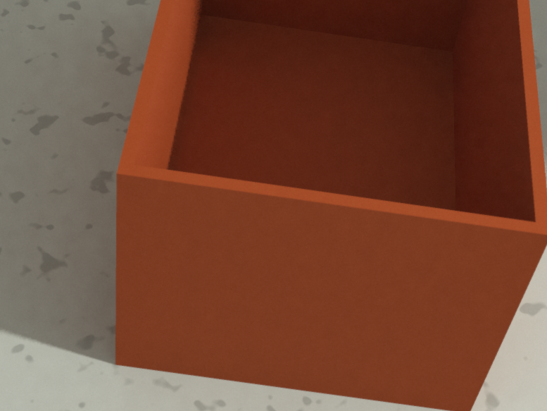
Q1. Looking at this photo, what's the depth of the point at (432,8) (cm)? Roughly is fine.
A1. 42 cm

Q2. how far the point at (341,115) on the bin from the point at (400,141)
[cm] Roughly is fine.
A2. 2 cm

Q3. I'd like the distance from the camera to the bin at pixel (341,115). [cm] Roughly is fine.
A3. 40 cm

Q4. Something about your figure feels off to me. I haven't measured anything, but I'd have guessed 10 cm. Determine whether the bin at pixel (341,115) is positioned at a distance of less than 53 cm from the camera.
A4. yes

